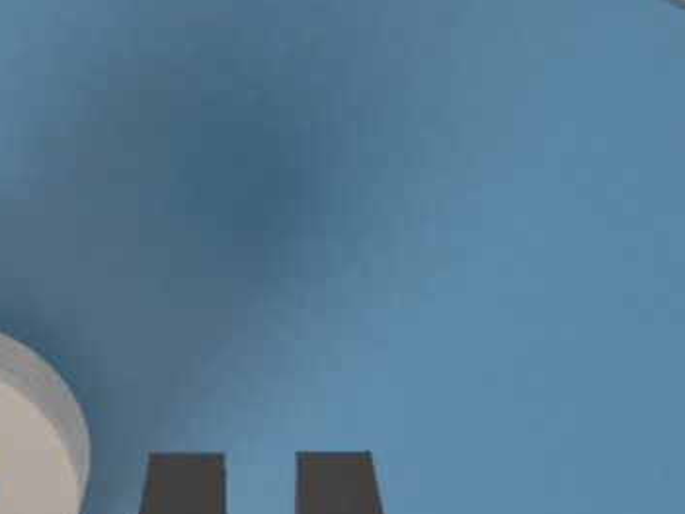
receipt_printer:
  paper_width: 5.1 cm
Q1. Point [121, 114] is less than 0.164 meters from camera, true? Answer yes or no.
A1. No

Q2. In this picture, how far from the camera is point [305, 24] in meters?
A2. 0.205 meters

